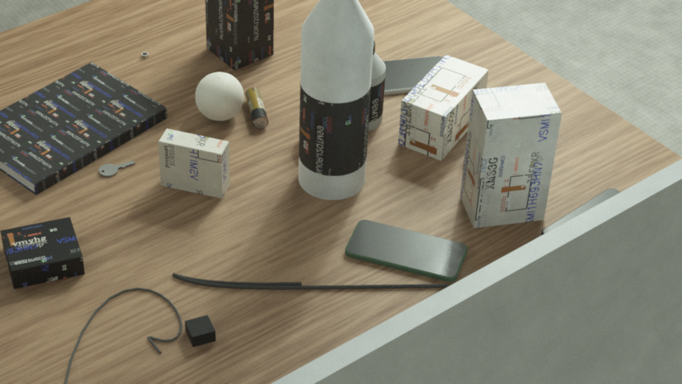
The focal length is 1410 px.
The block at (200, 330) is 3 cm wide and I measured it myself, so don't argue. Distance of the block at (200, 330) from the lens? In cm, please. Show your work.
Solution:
Physical size = 3.0 cm (as stated)
Opposite edges: (187, 334), (213, 327)
Size in pixels = √((213 − 187)² + (334 − 327)²) = 27 px
Depth = focal length × physical size ÷ size in pixels = 1410 × 3.0 ÷ 27 = 156.7 cm
